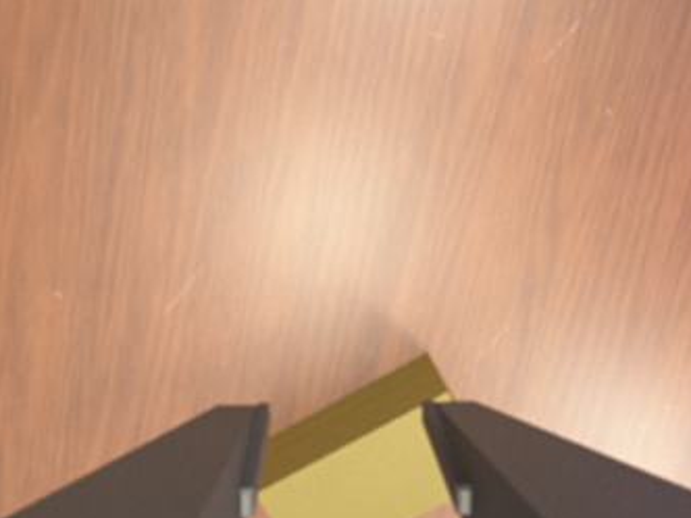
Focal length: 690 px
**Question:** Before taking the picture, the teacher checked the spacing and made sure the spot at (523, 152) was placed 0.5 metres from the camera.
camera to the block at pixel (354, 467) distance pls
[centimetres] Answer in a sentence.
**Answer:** That's 45.8 cm.

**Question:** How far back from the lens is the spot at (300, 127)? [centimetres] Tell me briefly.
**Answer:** 48.9 cm.

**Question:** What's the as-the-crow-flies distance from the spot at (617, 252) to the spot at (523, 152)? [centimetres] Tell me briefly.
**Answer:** Straight line: 10.3 cm.

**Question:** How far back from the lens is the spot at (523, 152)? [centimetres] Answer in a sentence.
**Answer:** That's given as 50 cm.

